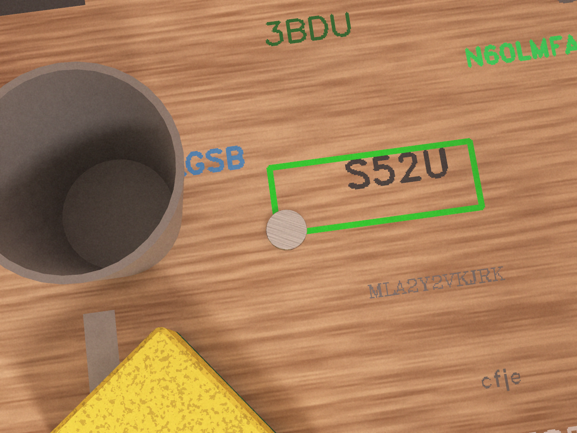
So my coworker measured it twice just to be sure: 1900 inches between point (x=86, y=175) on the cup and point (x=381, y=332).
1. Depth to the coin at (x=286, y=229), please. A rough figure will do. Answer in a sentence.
I'd estimate 14 inches.
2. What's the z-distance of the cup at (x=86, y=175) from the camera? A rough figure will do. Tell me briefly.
Roughly 14 inches from the viewpoint.
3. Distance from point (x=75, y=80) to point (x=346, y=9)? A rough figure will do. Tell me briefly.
Roughly 6 inches.
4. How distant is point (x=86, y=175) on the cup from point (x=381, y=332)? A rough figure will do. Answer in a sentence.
I think there's been a mix-up: it looks like 6 inches, not 1900 inches.
